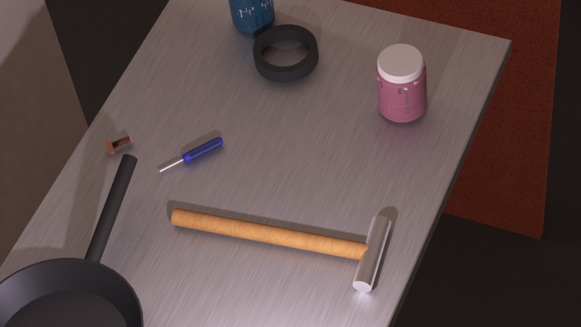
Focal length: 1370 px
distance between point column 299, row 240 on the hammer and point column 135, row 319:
0.25 m
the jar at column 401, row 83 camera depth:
1.96 m
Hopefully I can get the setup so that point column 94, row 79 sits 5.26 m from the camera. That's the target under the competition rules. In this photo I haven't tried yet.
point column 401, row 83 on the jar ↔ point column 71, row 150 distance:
1.05 m
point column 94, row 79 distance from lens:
3.34 m
